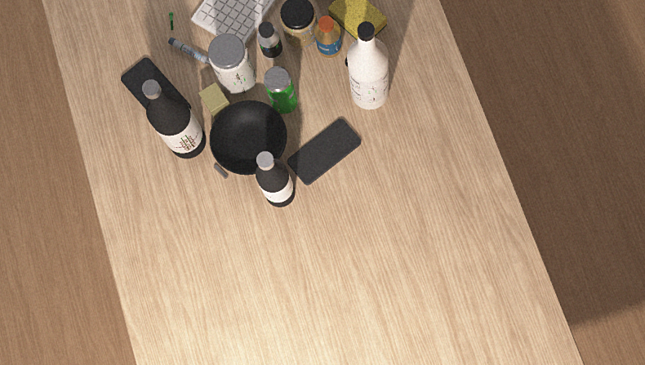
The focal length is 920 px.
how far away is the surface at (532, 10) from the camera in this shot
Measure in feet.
8.3 ft

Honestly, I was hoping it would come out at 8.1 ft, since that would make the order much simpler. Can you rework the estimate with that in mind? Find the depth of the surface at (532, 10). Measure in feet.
8.3 ft

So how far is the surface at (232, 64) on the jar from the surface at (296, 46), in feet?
0.7 ft

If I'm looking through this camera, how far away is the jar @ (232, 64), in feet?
5.7 ft

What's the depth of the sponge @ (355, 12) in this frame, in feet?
6.2 ft

